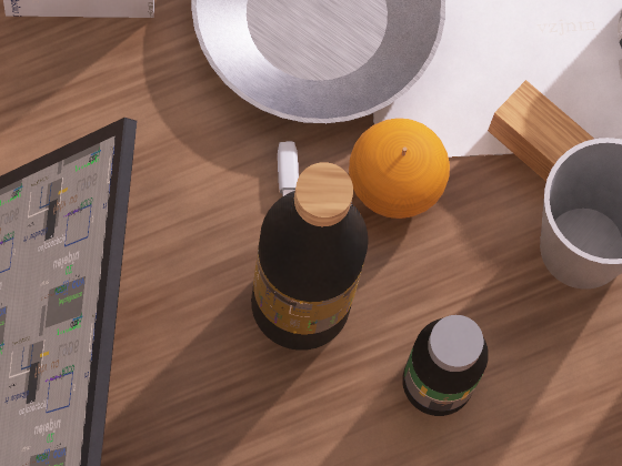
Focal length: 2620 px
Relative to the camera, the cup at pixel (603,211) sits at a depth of 1.6 m.
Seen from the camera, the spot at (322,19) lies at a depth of 1.63 m.
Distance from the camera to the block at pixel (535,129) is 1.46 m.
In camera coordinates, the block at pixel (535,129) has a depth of 1.46 m.
